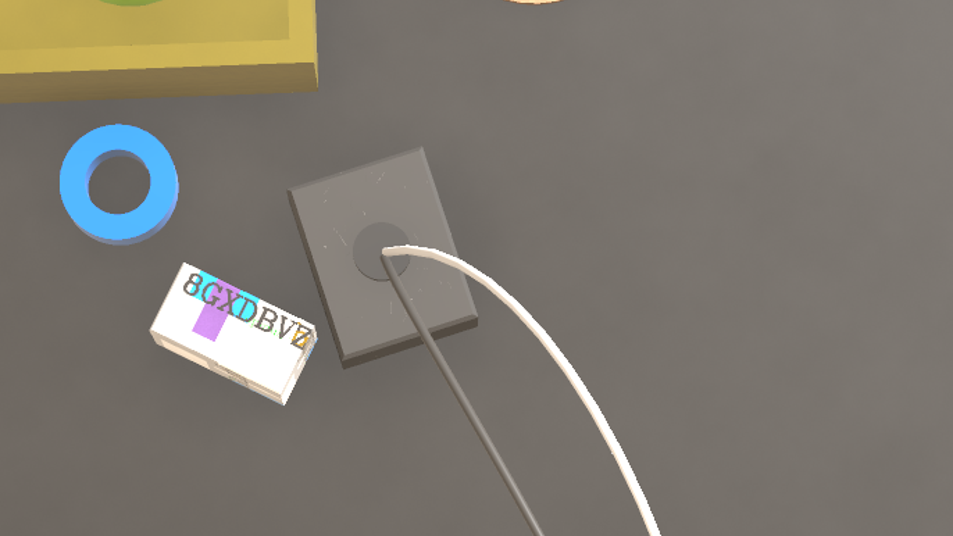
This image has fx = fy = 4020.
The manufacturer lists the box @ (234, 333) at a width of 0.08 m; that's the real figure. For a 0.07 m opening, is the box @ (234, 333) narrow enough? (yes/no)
No.
